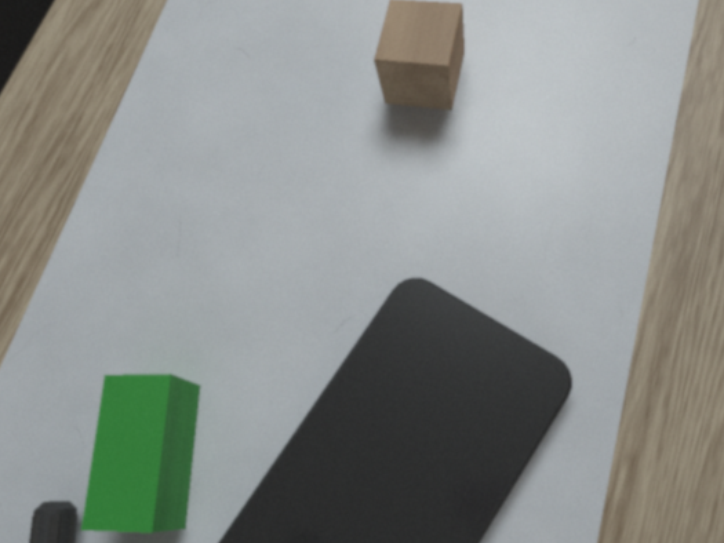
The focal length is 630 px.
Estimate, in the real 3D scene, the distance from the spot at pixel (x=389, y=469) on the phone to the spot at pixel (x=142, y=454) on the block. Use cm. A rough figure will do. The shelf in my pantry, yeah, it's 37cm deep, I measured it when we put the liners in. ~9cm
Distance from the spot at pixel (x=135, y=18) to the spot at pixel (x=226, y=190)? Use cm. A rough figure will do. approx 12cm
